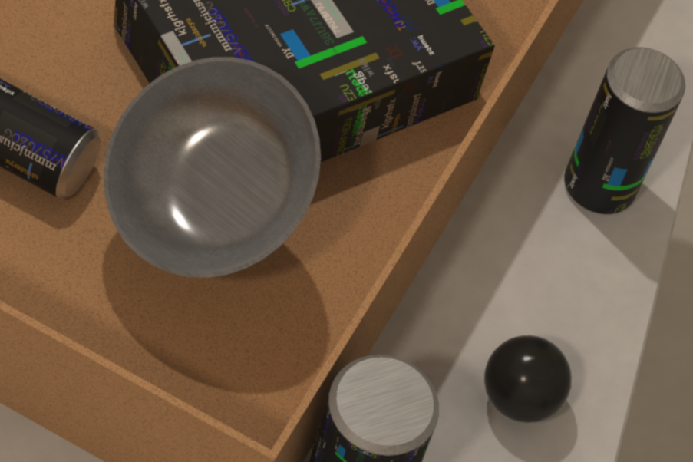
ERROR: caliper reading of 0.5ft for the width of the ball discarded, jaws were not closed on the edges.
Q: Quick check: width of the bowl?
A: 0.5ft.
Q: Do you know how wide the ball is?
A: 0.2ft.
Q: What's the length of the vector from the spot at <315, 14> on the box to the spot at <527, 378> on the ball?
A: 1ft.
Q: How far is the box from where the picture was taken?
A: 4.8ft.
